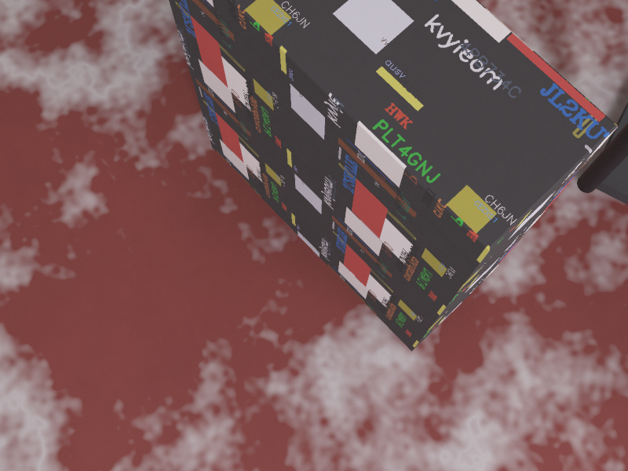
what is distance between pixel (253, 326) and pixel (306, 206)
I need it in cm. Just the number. 8.9
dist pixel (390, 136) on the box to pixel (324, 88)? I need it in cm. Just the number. 2.7
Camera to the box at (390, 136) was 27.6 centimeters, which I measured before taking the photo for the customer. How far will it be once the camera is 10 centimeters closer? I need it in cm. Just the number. 17.6
